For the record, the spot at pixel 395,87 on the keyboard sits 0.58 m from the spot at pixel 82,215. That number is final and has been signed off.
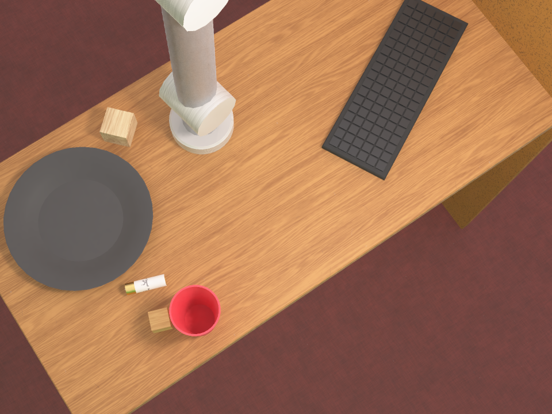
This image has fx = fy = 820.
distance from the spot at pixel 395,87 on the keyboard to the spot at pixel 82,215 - 0.58 m
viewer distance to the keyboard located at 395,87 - 1.44 m
